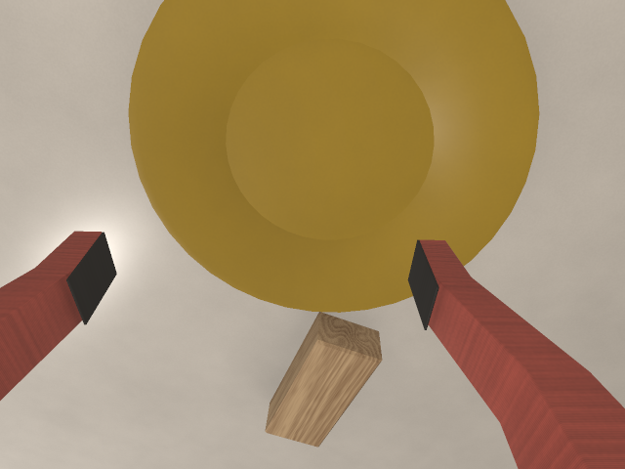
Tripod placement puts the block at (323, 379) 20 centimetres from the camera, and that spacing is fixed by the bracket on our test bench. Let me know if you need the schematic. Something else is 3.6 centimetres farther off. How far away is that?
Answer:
23.6 centimetres.
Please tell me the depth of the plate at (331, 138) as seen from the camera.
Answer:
~15.2 centimetres.
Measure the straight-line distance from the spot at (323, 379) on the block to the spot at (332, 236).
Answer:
~7.6 centimetres.
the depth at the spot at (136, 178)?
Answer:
~17 centimetres.
